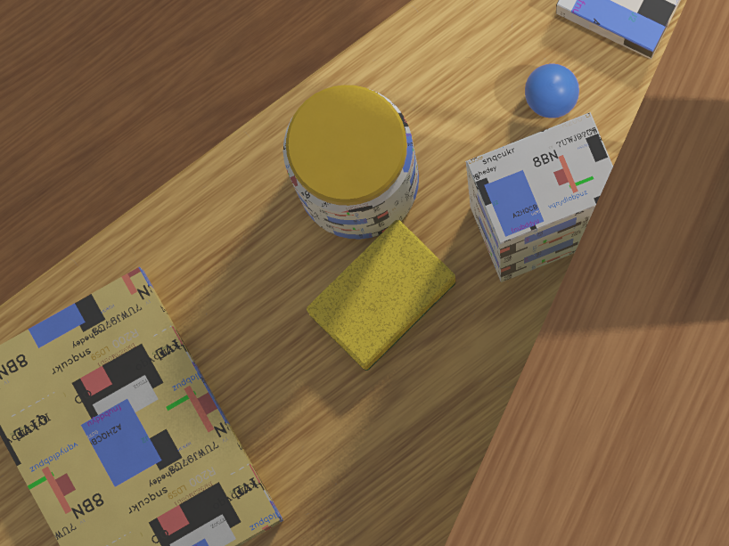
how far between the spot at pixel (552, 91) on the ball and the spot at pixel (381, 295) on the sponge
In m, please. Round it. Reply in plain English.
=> Roughly 0.2 meters.
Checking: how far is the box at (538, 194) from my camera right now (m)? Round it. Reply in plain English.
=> Close to 1.6 meters.
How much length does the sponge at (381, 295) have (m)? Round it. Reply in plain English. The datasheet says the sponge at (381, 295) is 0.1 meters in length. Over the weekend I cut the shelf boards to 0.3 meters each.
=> 0.1 meters, as you mentioned.
